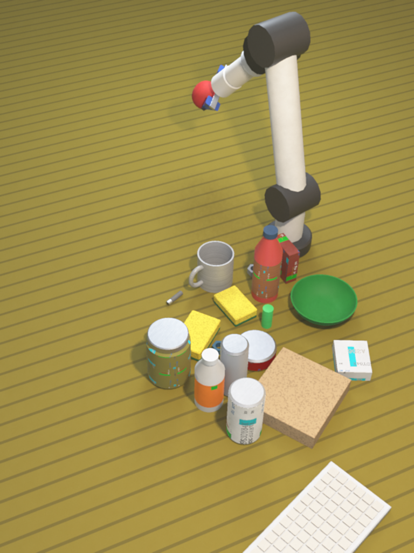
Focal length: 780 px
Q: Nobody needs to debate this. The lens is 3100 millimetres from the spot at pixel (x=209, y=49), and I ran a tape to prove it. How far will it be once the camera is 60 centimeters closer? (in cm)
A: That would be 250 centimeters.
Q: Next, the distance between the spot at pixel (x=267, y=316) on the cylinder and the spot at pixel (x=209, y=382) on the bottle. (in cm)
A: 32 centimeters
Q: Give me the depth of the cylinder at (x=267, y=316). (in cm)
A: 204 centimeters.
